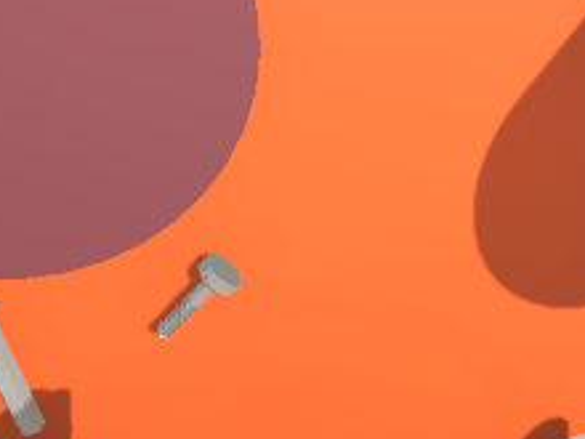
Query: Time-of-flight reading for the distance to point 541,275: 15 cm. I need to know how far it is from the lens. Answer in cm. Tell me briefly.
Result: You said it's 15 cm.
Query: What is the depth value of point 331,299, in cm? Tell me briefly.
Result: 14.3 cm.
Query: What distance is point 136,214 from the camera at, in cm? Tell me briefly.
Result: That's 12 cm.
